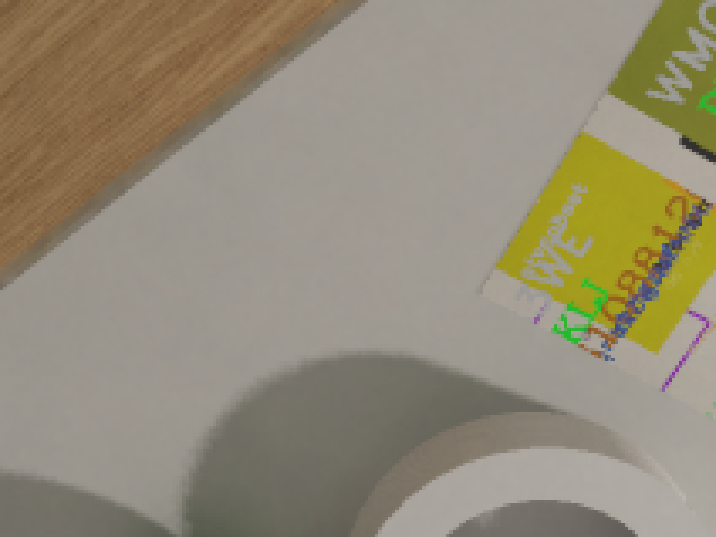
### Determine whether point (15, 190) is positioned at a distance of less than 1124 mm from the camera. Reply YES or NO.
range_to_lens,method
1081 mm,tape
YES.

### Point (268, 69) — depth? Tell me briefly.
In camera coordinates, point (268, 69) has a depth of 298 mm.

